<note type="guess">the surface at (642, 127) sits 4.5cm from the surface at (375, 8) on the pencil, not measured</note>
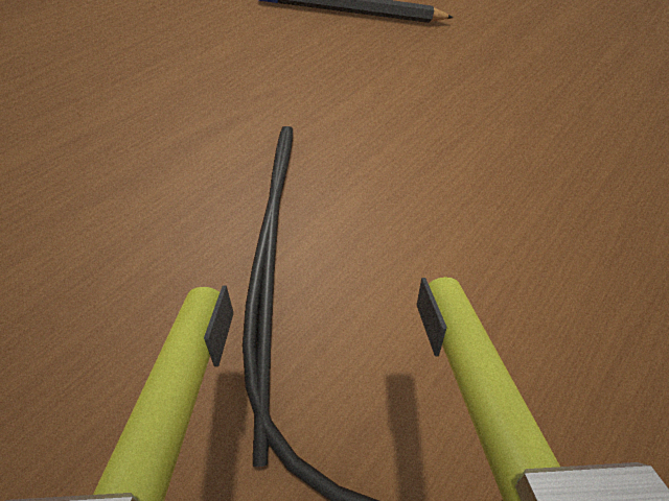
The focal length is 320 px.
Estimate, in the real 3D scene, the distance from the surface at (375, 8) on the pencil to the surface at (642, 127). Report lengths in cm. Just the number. 22.3
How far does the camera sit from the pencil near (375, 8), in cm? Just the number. 24.1
